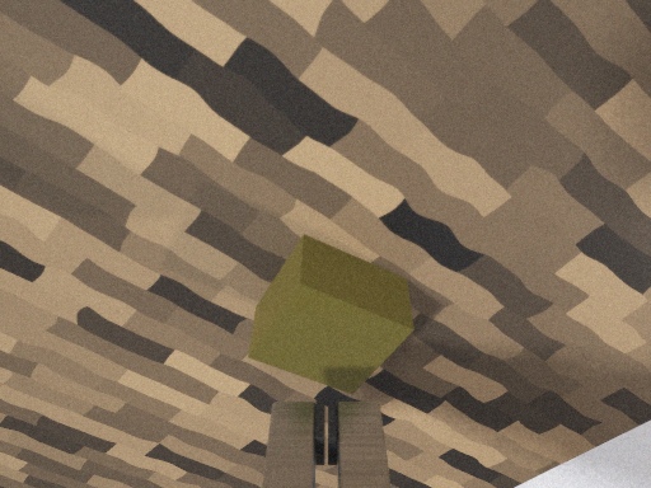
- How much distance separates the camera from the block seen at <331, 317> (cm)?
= 17.4
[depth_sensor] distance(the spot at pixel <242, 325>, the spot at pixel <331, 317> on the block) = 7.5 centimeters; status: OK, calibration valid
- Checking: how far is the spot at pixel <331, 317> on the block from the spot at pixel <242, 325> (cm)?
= 7.5
